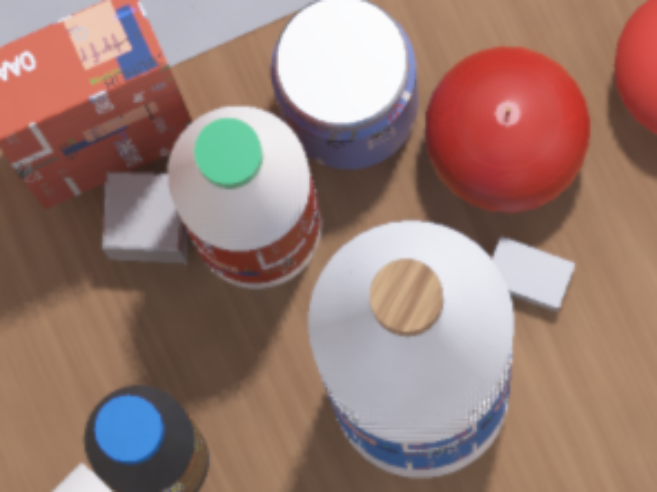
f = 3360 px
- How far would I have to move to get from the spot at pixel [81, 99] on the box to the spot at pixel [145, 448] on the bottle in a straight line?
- Around 0.16 m
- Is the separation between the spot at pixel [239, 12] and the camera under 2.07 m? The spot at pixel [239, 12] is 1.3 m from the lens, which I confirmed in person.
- Yep
